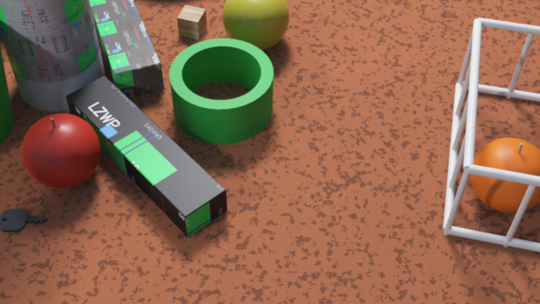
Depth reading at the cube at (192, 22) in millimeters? 778 mm
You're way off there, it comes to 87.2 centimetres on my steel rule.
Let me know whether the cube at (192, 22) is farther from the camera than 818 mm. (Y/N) Y
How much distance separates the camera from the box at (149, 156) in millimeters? 719 mm
